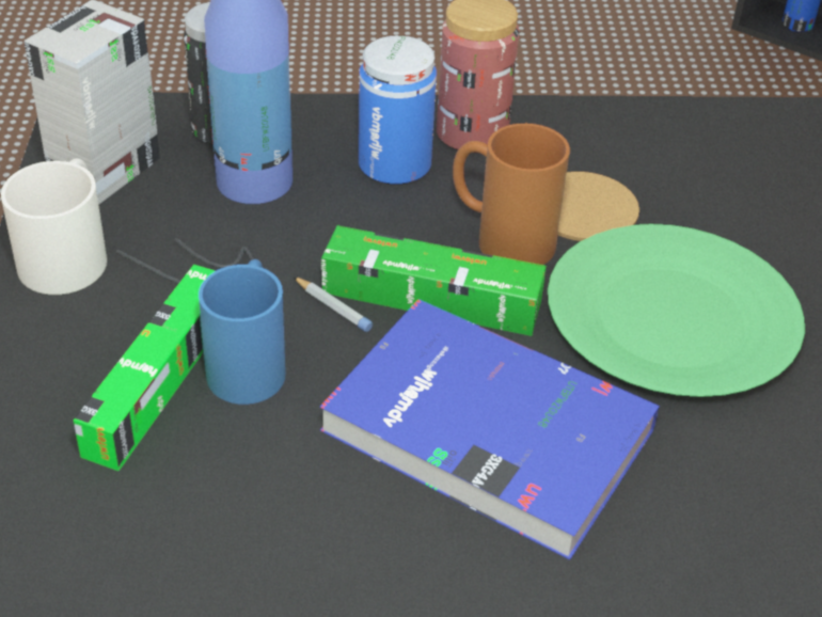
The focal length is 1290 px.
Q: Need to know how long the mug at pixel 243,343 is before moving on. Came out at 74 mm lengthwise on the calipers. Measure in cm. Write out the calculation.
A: Real span = 7.4 cm (your figure)
So the length is 7.4 cm.
